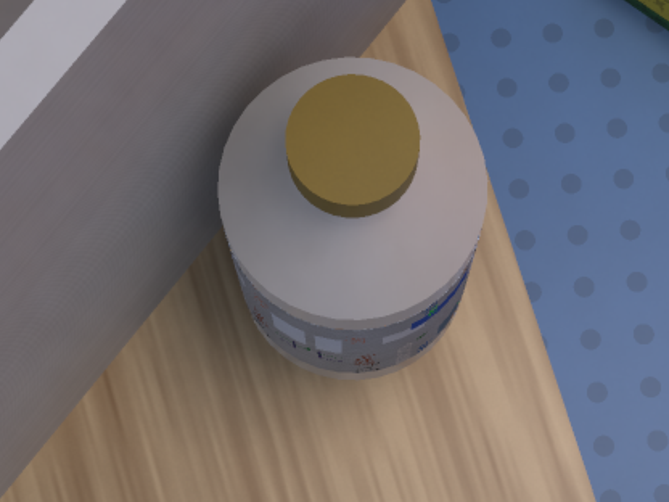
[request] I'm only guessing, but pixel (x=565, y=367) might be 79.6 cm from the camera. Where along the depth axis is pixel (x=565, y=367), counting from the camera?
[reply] About 58.7 cm.
